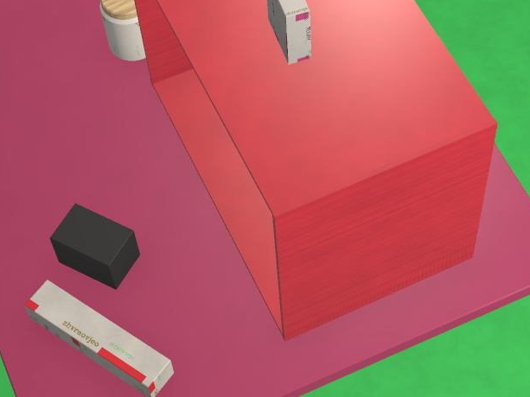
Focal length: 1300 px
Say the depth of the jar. 185 centimeters
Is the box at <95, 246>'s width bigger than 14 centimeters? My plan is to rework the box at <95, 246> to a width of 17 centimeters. no
